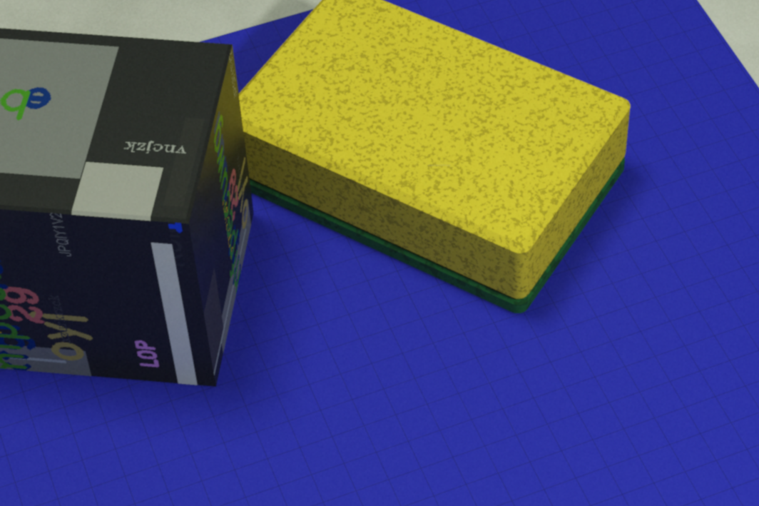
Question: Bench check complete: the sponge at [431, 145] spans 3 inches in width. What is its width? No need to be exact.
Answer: 3 inches.

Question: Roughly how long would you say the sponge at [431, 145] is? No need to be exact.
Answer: 5 inches.

